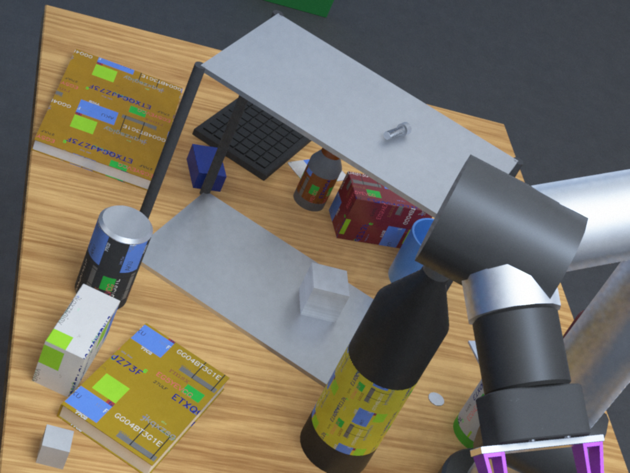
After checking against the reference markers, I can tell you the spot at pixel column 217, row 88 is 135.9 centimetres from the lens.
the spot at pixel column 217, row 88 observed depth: 135.9 centimetres
